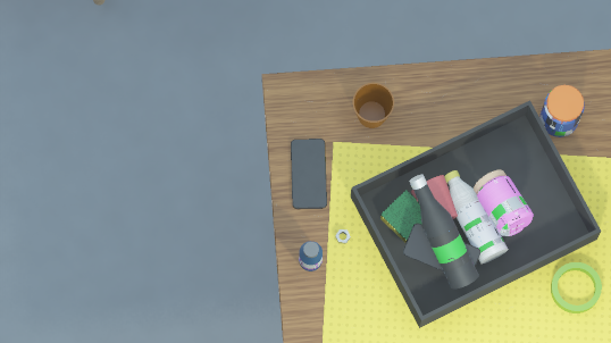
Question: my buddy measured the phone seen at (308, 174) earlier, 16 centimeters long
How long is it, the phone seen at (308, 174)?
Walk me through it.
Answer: Physical size ~ 16.0 cm (given)
No estimate is needed, so the answer is 16.0 cm.
